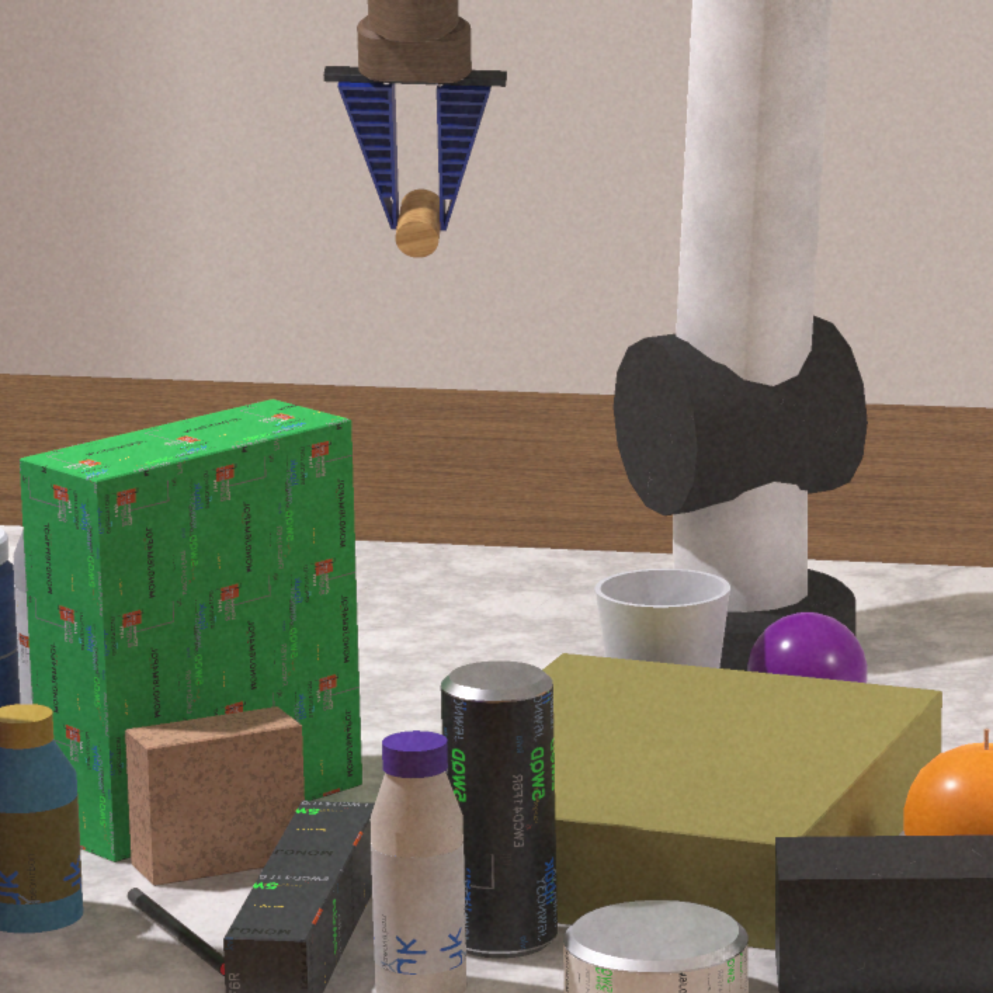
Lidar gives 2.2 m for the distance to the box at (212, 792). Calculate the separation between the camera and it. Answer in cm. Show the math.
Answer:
Depth = 220.0 cm (from the question)
So the depth is 220.0 cm.
